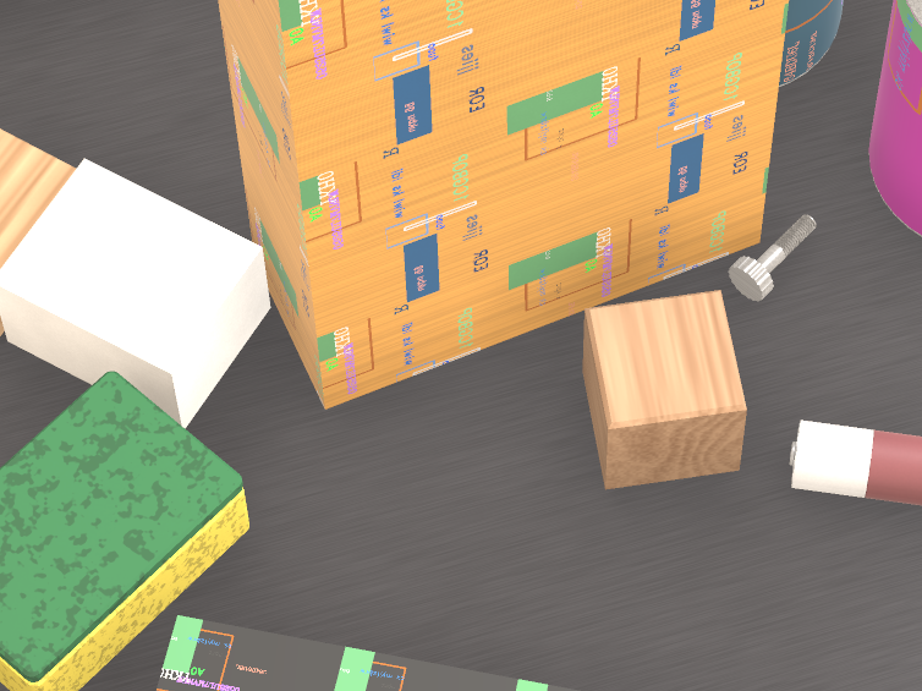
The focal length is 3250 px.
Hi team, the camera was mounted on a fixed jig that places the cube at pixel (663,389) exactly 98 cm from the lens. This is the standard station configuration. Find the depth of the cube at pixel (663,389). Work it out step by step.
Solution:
Depth = 98.0 cm (from the question)
No estimate is needed, so the answer is 98.0 cm.
